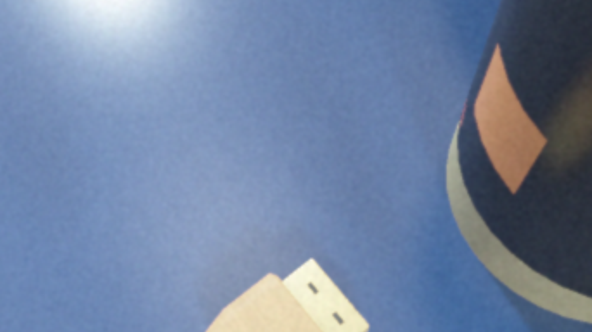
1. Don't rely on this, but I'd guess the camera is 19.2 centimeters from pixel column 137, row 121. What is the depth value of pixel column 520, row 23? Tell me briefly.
Estimated at 9.4 centimeters.
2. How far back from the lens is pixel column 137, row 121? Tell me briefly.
Roughly 16.4 centimeters from the viewpoint.
